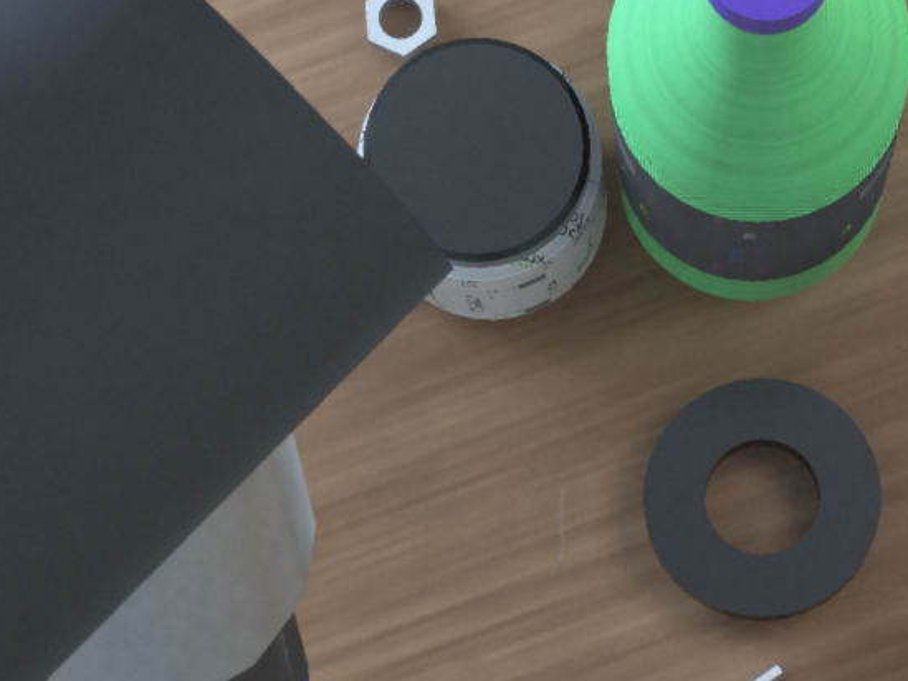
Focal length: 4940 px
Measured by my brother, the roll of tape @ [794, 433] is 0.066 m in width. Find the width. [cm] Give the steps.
Real size: about 6.6 cm, as given
No estimate is needed, so the answer is 6.6 cm.
